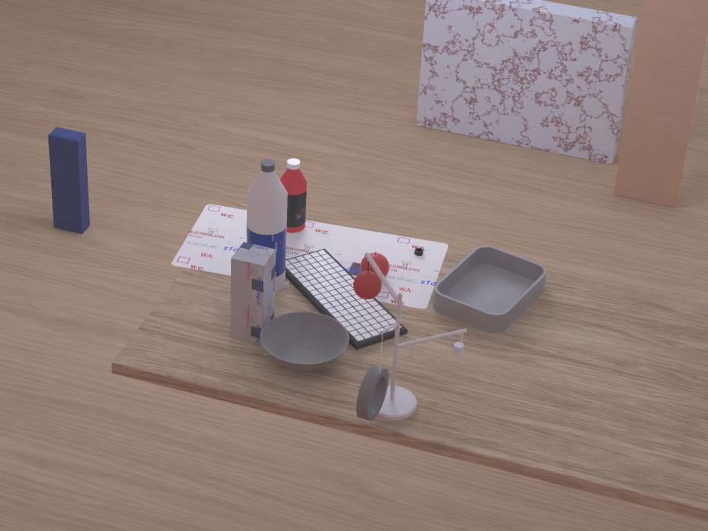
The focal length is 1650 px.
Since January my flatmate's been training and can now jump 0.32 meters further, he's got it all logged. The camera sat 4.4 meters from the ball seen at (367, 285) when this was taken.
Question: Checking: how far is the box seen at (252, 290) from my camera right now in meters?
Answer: approx. 4.65 meters

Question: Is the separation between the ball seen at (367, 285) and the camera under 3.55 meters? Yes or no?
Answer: no

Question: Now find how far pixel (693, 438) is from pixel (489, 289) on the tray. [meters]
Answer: approx. 0.84 meters

